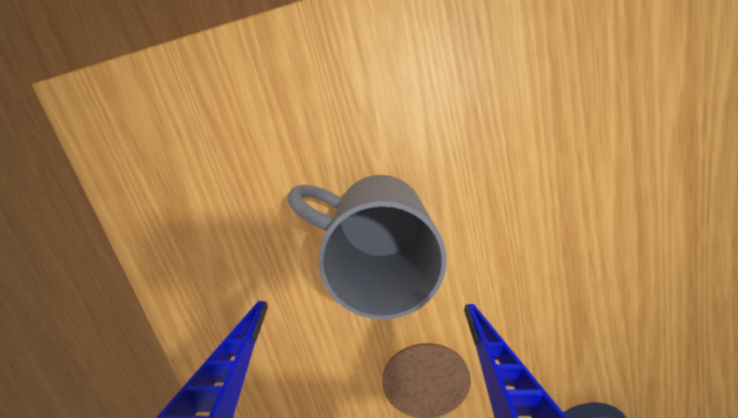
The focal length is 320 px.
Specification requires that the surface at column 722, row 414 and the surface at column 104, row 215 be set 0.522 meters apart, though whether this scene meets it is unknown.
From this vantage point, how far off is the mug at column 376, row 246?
0.299 meters
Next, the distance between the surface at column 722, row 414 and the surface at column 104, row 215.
0.673 meters
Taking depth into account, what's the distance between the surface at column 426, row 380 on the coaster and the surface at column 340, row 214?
0.243 meters
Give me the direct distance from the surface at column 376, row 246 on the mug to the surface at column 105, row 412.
1.887 meters
